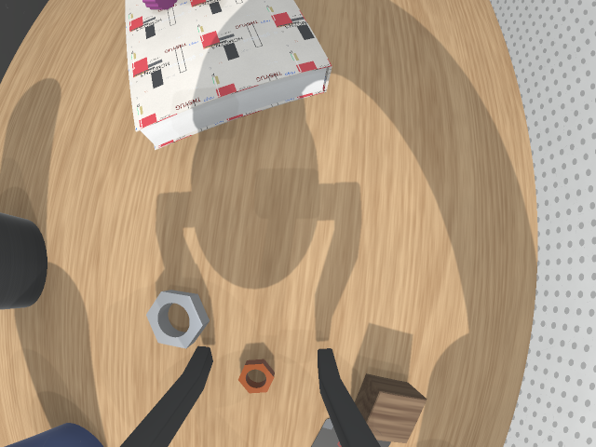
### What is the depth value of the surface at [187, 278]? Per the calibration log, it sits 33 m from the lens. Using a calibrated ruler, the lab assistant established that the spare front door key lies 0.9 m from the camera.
That 33 m doesn't fit this picture. I'd estimate 0.18 m.

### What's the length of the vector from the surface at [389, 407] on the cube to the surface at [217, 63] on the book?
Roughly 0.233 m in a straight line.

